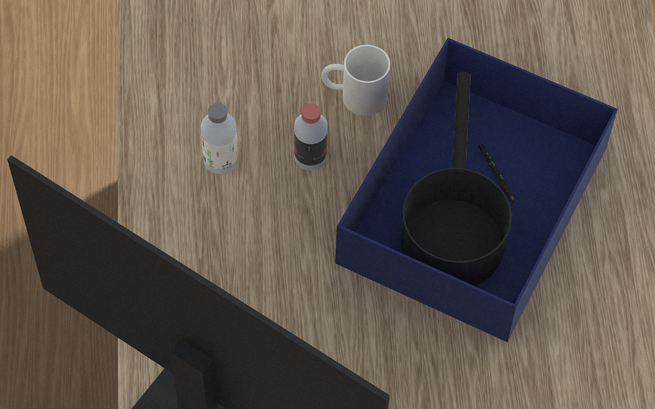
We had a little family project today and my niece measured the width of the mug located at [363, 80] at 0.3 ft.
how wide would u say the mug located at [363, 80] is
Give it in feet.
0.3 ft

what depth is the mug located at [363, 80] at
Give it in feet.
8.5 ft

